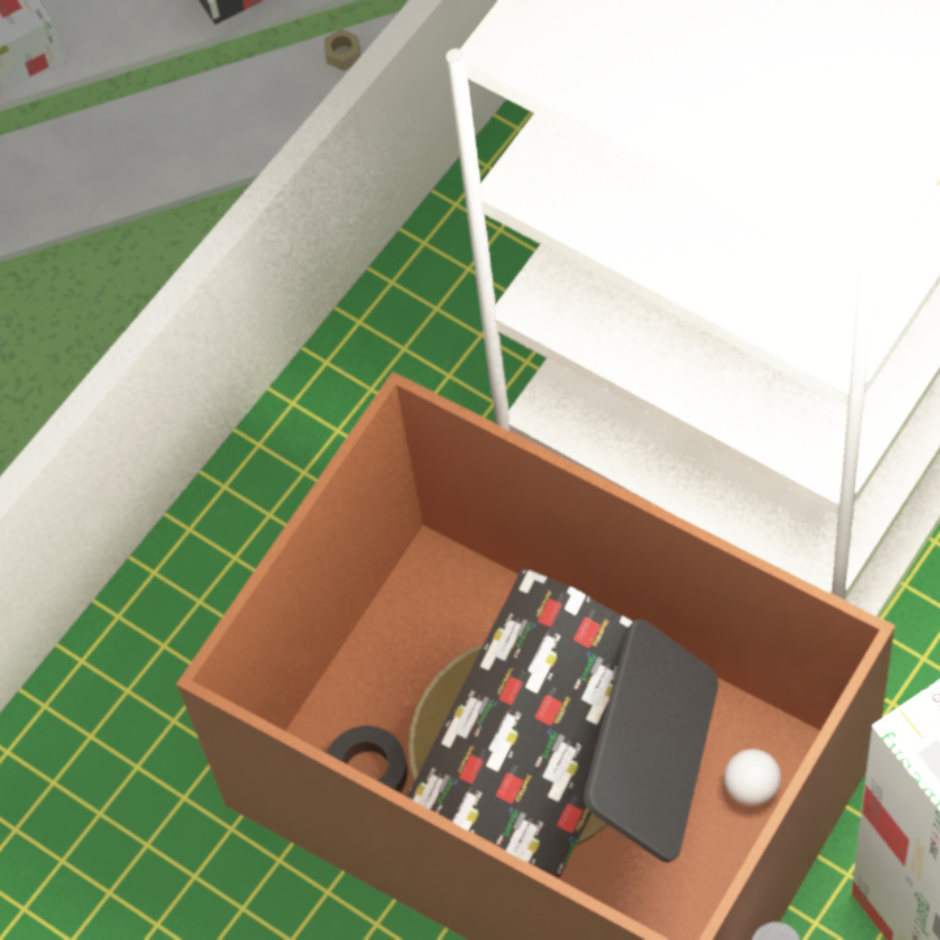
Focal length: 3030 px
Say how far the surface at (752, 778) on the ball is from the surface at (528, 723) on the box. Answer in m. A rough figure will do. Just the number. 0.2
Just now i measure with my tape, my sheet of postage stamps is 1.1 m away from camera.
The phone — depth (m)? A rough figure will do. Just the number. 1.9
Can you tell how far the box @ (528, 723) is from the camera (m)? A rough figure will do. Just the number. 2
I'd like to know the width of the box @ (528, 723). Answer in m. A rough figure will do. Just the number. 0.1
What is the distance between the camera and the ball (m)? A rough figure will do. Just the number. 2.1
